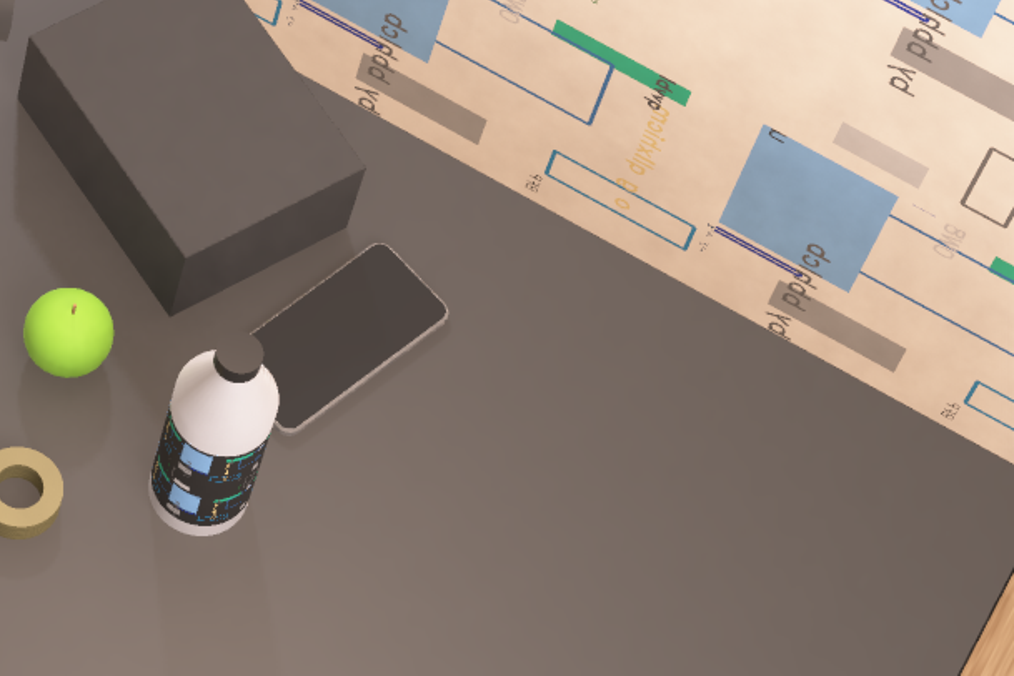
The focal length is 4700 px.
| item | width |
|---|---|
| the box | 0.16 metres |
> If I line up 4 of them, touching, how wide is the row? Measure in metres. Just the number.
0.64
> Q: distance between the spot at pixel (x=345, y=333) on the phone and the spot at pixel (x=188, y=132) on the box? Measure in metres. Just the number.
0.17
